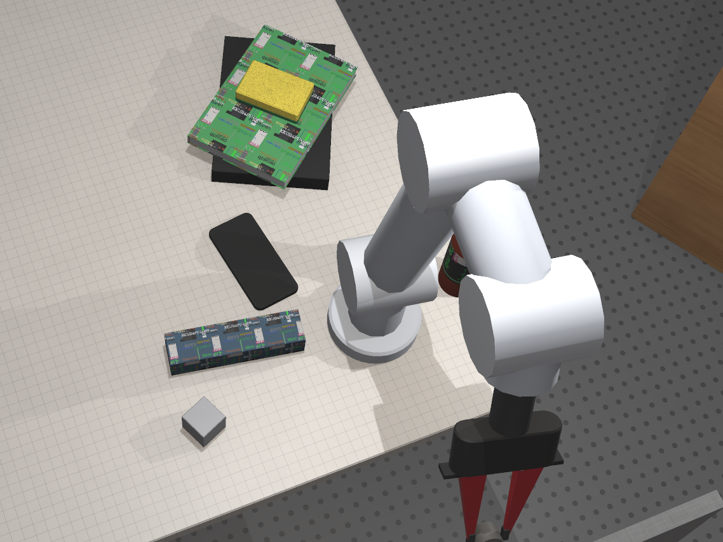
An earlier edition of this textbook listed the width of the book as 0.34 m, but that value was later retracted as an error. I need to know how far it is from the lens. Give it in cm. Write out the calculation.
True size ≈ 17.0 cm
Edges: (228, 77), (319, 134)
Size in the image = √((319 − 228)² + (134 − 77)²) = 107 px
Focal length ≈ 1200 px
Distance = focal length × true size / size in the image = 1200 × 17.0 / 107 = 190.7 cm
